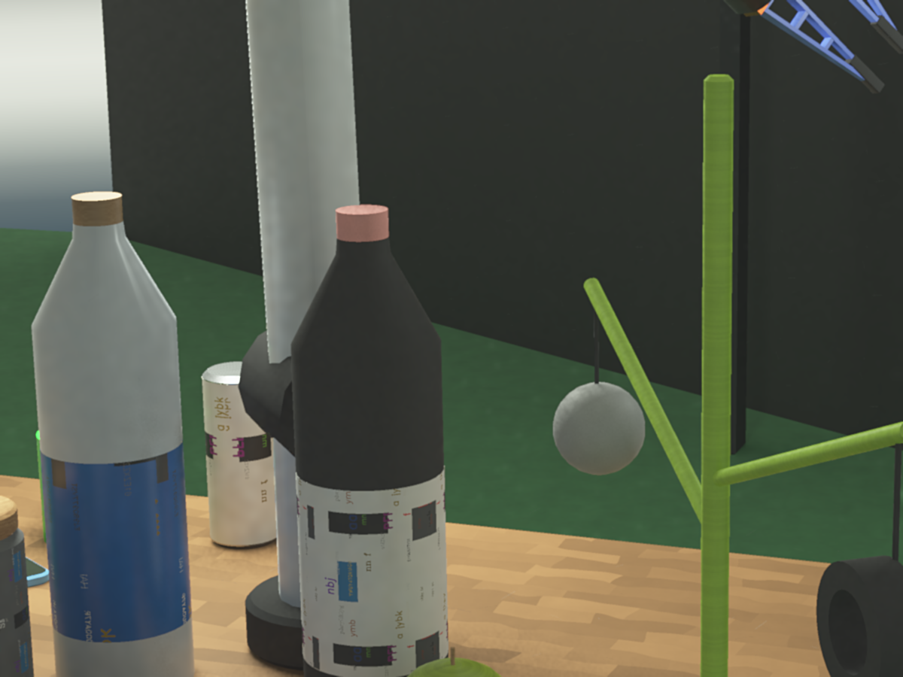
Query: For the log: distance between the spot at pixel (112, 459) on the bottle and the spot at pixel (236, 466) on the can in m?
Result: 0.298
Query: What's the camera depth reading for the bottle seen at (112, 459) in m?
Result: 1.297
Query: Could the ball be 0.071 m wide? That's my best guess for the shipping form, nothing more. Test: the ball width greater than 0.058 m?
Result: nope
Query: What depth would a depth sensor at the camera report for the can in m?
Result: 1.591
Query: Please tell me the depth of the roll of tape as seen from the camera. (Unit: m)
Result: 0.823
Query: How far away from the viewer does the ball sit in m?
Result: 1.099
